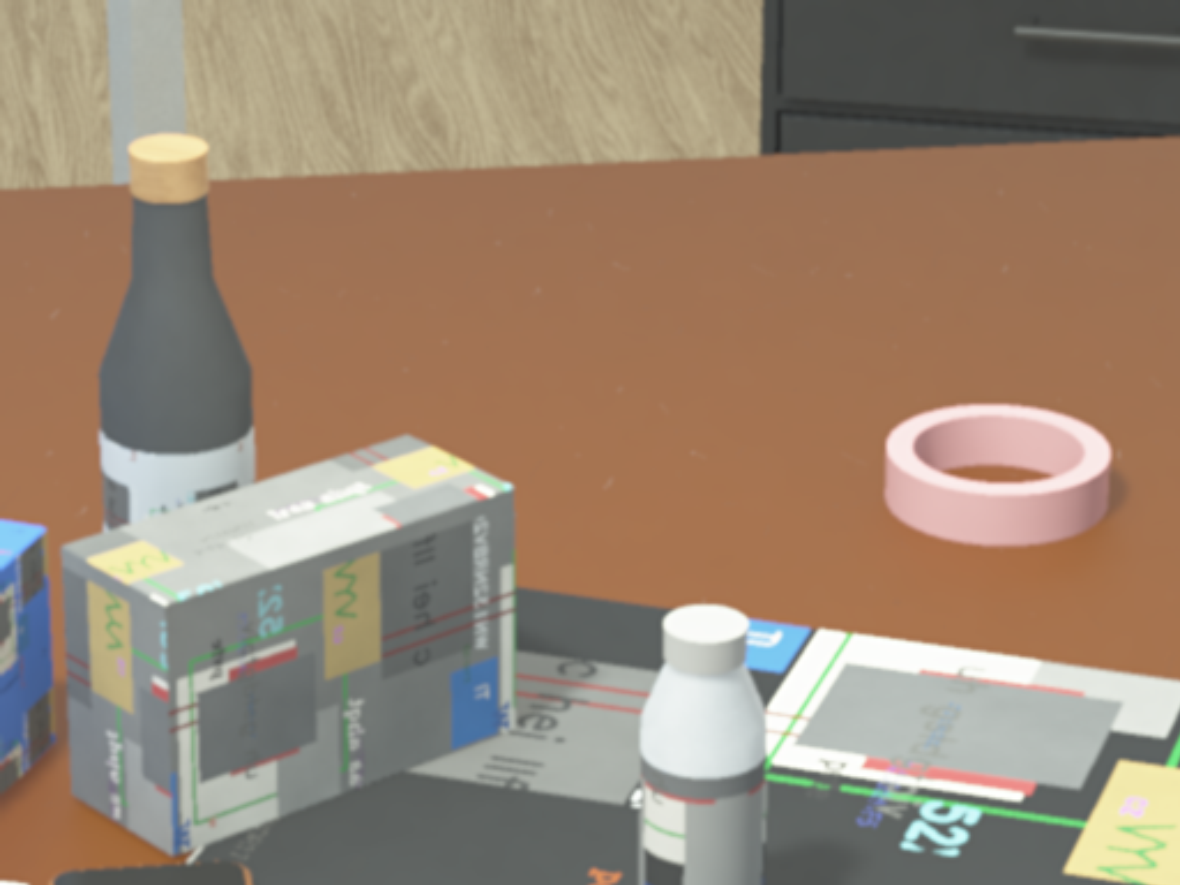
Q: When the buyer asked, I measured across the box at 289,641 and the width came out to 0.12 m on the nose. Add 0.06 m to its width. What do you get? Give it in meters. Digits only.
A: 0.18
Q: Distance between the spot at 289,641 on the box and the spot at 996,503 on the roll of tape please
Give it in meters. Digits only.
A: 0.38
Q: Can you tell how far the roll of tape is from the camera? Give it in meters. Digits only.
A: 2.11
